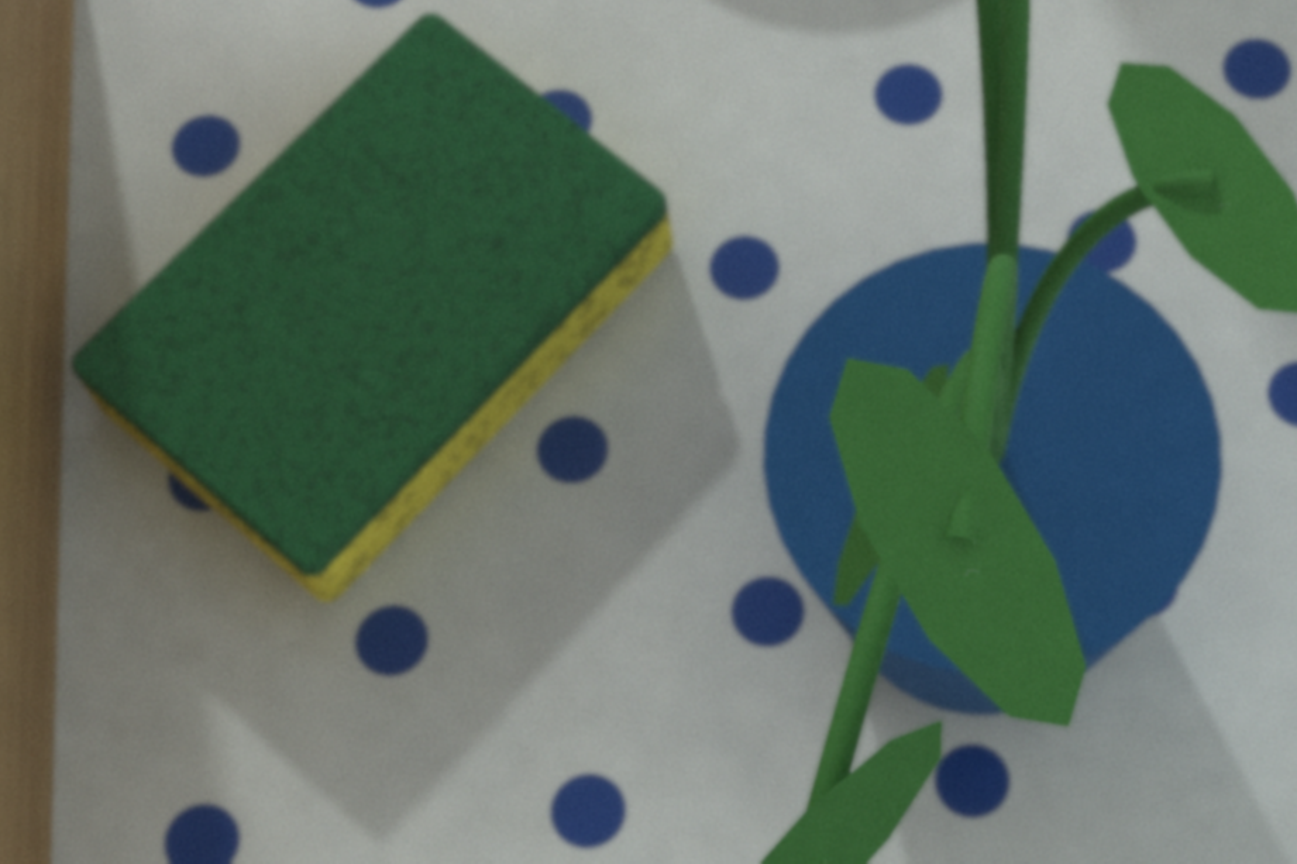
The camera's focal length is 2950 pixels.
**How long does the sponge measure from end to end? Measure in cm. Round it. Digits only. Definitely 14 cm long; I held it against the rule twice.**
14

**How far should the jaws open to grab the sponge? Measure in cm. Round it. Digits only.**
9

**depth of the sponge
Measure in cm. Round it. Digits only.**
77

